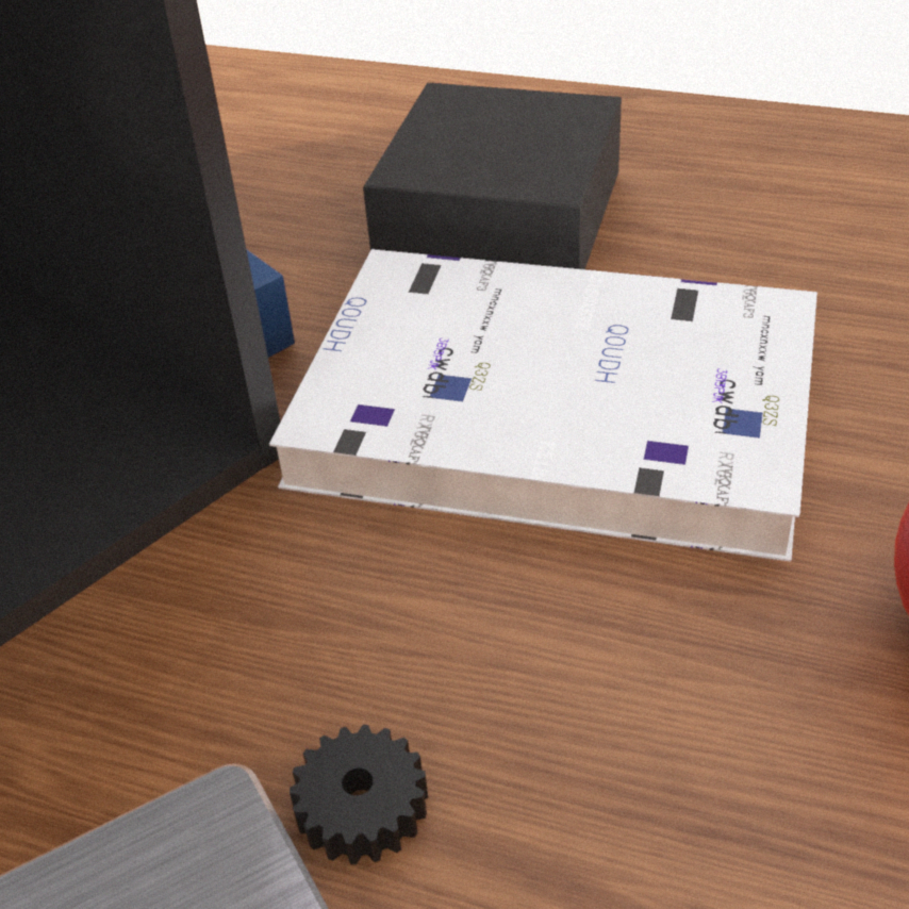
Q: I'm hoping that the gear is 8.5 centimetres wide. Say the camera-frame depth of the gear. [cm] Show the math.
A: True span ≈ 4.1 cm
Opposite edges: (293, 804), (426, 784)
Span in the image = √((426 - 293)² + (804 - 784)²) = 134 px
Focal length ≈ 1260 px
Distance from the camera = focal length · true span / span in the image = 1260 · 4.1 / 134 = 38.6 cm
